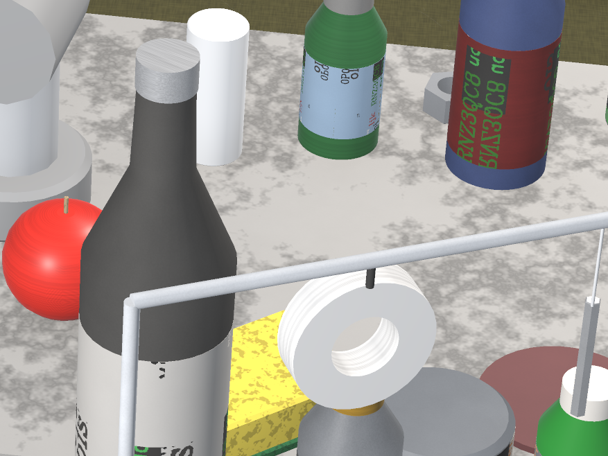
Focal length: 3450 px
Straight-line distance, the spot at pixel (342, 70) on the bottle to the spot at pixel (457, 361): 0.22 m.
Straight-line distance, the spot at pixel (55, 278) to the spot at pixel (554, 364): 0.28 m.
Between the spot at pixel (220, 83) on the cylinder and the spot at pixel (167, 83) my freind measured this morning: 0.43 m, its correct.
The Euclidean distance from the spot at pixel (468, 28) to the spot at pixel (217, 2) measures 1.39 m.
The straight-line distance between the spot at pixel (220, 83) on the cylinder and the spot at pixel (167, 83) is 0.43 m.
